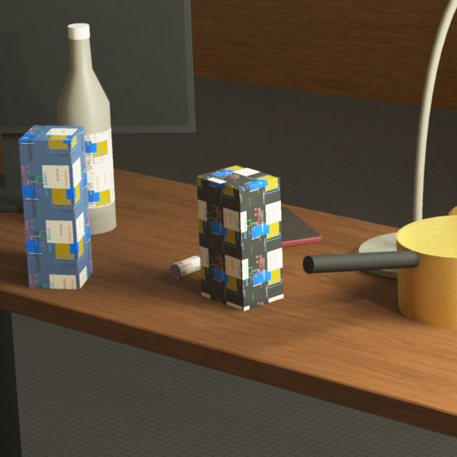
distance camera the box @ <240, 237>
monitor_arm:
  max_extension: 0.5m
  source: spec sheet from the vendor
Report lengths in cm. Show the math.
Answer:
Actual span ~ 19.0 cm
Edge pixels: (237, 165), (242, 310)
Apparent span = sqrt((242 - 237)**2 + (310 - 165)**2) = 145 px
Focal length ~ 2000 px
Distance from the camera = focal length * actual span / apparent span = 2000 * 19.0 / 145 = 262.1 cm
